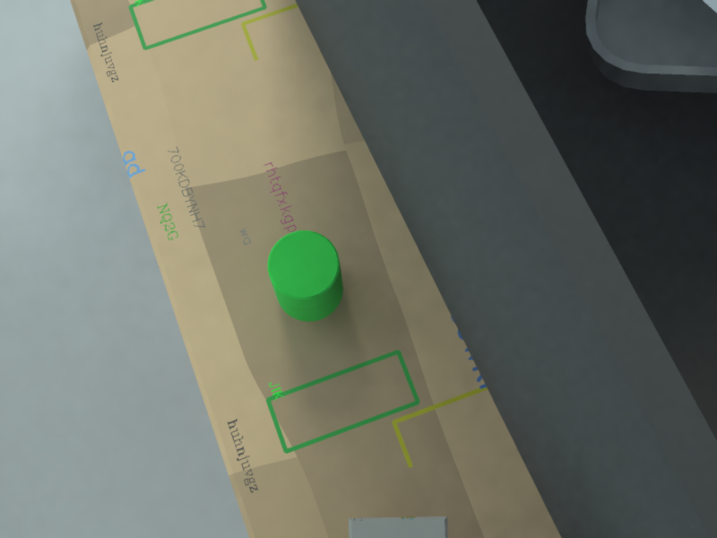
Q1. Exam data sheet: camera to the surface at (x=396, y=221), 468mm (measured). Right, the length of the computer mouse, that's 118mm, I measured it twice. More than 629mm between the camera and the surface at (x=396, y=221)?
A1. no

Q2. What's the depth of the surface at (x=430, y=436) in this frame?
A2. That's 444mm.

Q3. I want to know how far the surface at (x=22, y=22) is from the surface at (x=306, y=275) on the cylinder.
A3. It comes to 1072mm.

